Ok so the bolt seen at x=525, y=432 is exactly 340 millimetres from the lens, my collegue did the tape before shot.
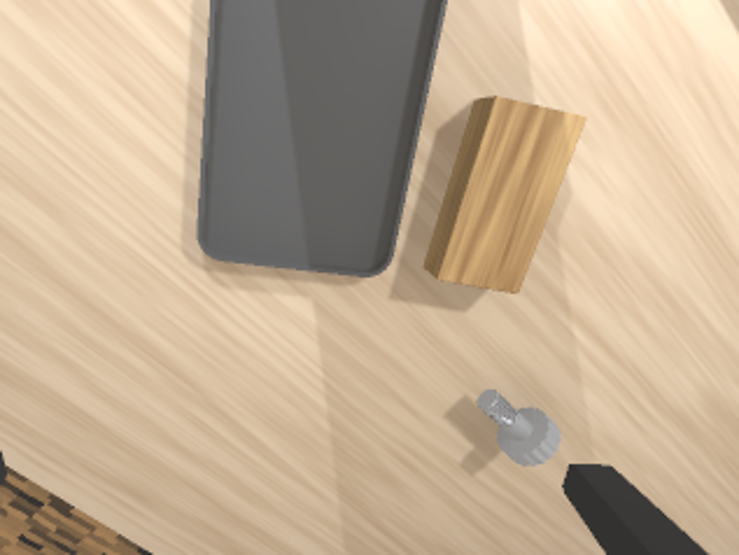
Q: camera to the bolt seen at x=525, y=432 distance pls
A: 340 millimetres
